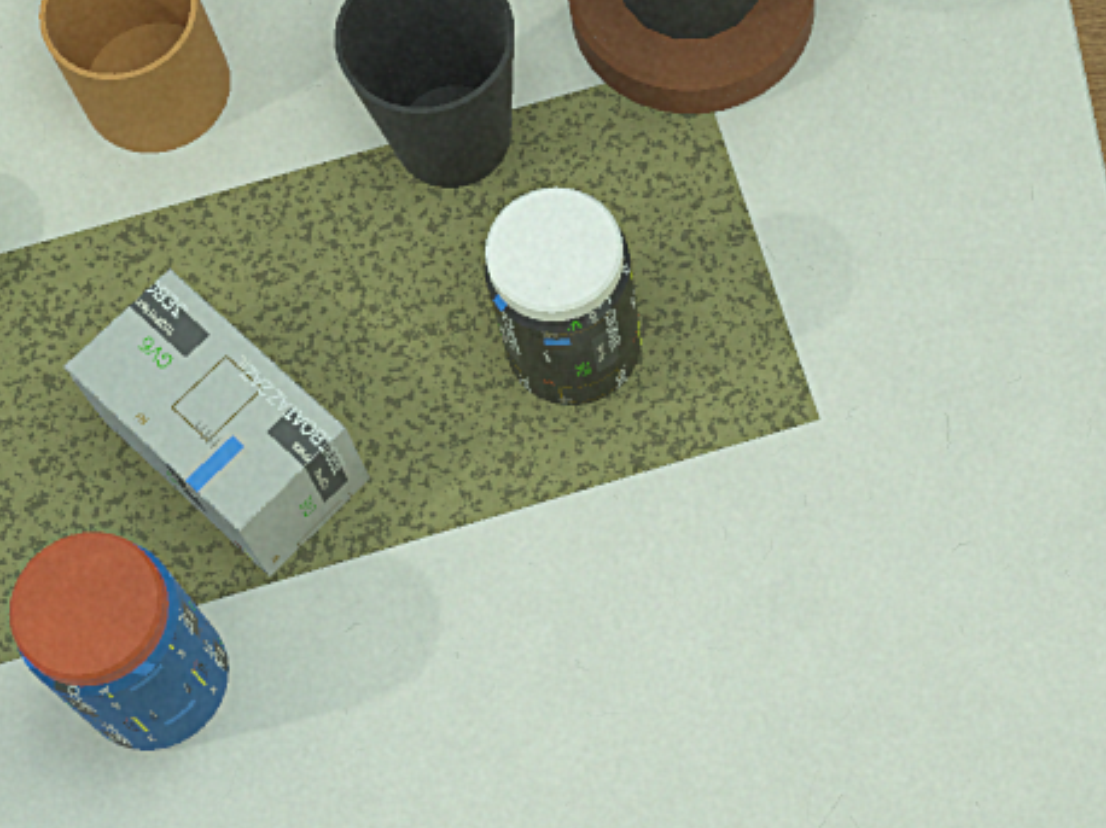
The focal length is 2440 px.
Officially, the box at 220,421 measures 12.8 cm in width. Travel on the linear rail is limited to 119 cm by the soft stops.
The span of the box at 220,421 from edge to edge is 12.8 cm.
